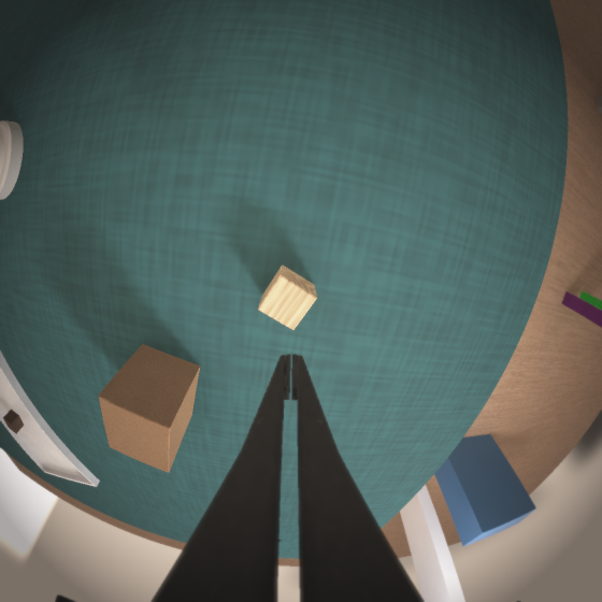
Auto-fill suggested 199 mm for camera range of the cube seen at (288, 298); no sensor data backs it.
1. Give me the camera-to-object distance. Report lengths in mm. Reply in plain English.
The distance between the lens and the cube seen at (288, 298) is 167 mm.
